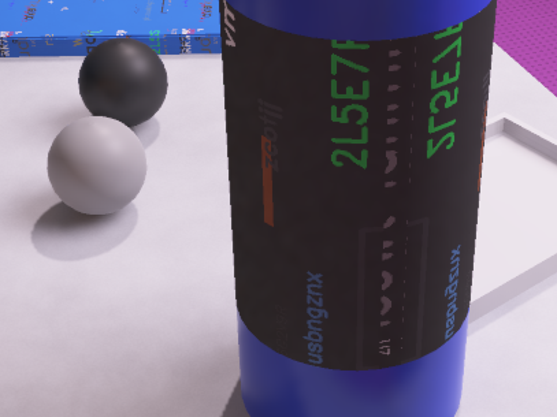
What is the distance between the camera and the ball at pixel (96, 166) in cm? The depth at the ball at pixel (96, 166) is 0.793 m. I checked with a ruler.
79.3 cm
